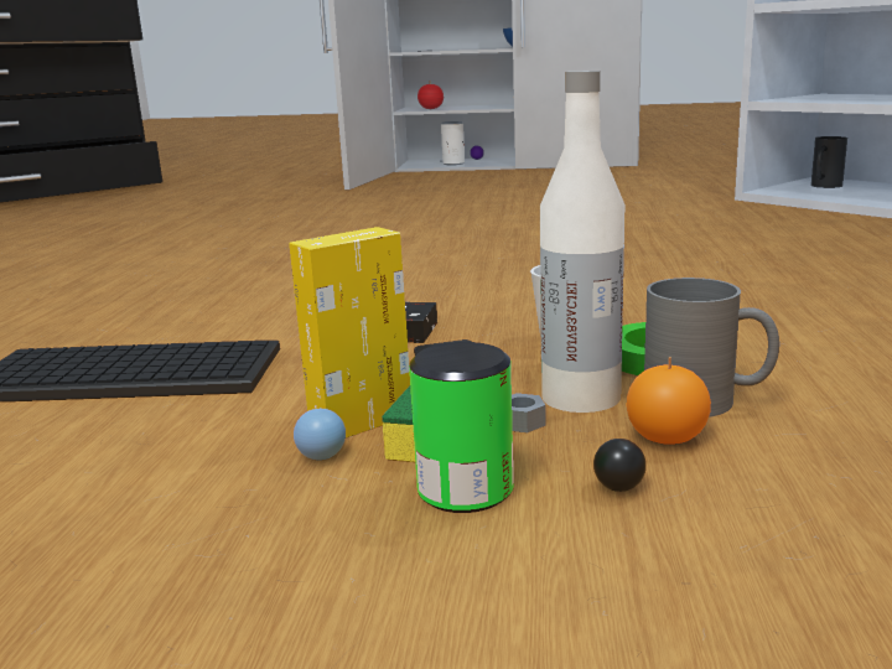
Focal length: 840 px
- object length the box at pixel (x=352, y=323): 18 centimeters
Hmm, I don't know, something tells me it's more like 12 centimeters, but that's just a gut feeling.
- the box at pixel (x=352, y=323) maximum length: 18 centimeters
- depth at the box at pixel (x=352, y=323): 72 centimeters
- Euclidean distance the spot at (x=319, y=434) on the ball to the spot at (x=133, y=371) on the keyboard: 31 centimeters
